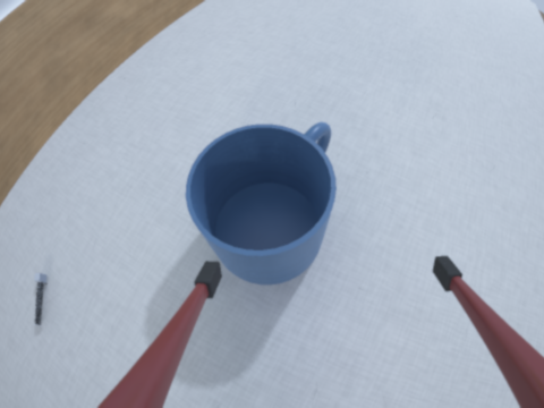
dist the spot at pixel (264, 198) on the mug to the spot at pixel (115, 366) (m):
0.186
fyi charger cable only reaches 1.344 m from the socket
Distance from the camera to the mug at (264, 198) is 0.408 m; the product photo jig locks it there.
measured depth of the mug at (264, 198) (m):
0.408
